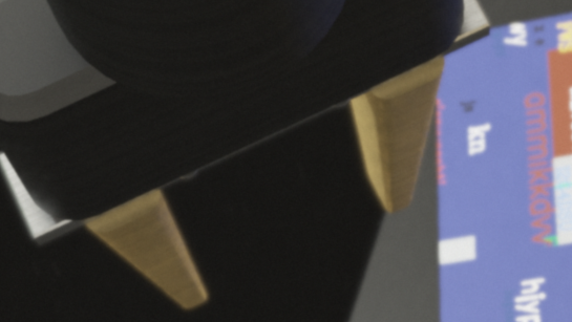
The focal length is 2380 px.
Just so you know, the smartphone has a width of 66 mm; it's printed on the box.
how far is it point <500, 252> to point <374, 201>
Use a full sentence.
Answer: Between point <500, 252> and point <374, 201>, the distance is 981 mm.
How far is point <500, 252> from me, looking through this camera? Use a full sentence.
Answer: The range from the camera to point <500, 252> is 761 mm.
